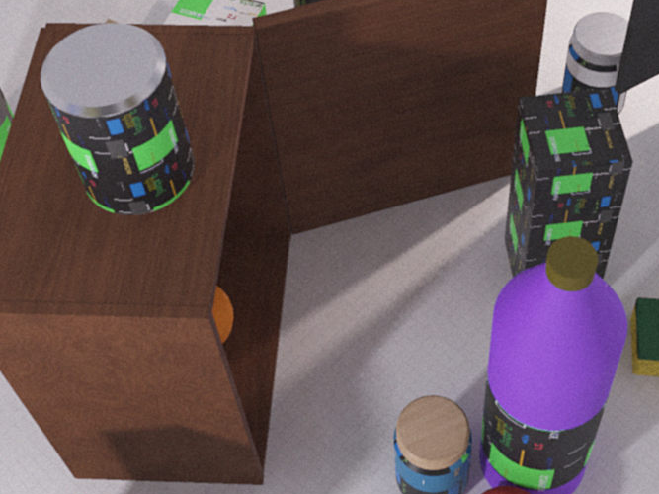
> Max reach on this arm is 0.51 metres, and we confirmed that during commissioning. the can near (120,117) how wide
0.072 metres.
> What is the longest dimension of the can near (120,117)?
0.125 metres.
